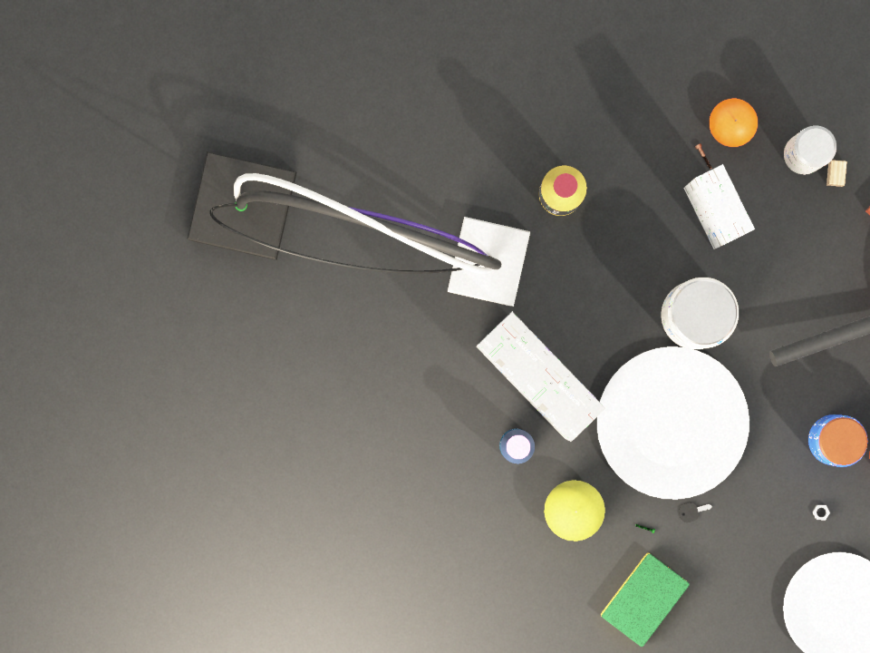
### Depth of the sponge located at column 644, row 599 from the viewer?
3.91m from the camera.

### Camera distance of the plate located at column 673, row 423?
About 3.94m.

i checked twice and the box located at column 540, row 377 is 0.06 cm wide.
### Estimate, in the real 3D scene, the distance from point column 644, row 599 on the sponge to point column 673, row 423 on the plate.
0.23m

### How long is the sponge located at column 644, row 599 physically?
Looks like 0.1m.

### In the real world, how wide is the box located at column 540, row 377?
Roughly 0.06m. The 0.06 cm figure must have the wrong number or unit.

